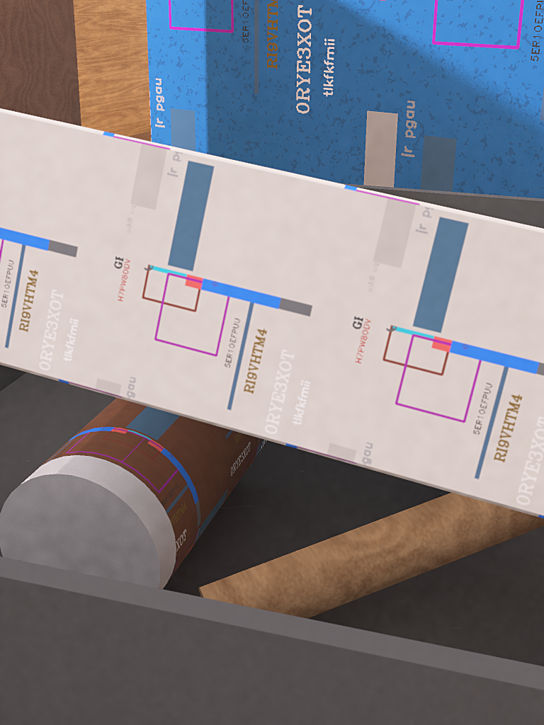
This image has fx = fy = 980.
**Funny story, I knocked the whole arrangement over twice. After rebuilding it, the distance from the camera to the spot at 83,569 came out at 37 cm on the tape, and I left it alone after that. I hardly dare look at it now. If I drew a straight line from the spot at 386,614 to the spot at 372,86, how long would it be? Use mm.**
551 mm

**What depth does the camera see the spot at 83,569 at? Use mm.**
370 mm

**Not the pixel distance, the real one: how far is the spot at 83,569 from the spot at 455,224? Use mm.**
227 mm

